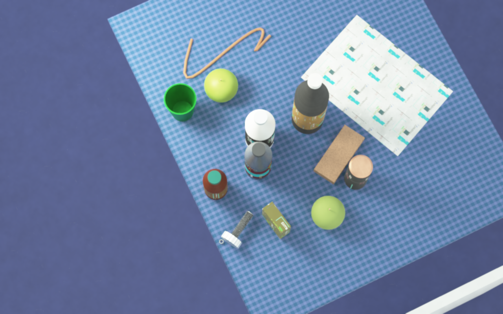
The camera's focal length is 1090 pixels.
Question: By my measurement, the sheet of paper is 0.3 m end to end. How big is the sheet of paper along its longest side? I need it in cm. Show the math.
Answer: Real size ≈ 30.0 cm (as stated)
No estimate is needed, so the answer is 30.0 cm.
